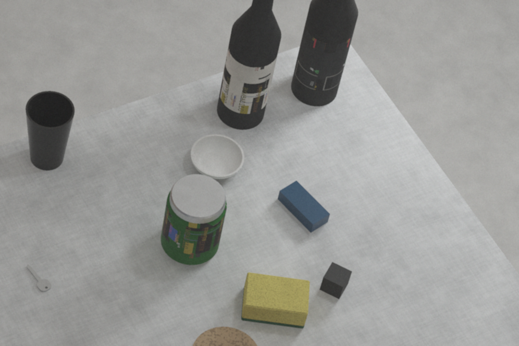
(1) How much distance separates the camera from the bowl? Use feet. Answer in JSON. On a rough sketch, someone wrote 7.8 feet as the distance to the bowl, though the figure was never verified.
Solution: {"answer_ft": 8.9}
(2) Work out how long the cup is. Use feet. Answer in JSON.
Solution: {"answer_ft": 0.4}
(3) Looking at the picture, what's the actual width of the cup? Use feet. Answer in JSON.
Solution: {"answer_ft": 0.2}
